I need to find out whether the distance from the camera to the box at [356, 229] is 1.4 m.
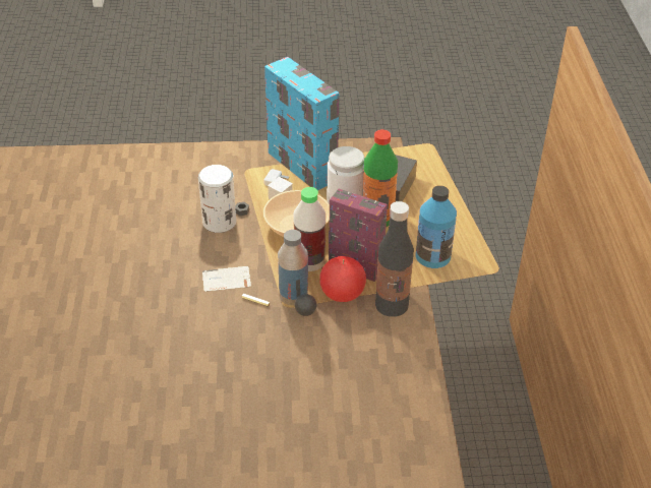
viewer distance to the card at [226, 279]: 1.81 m
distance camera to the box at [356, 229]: 1.74 m
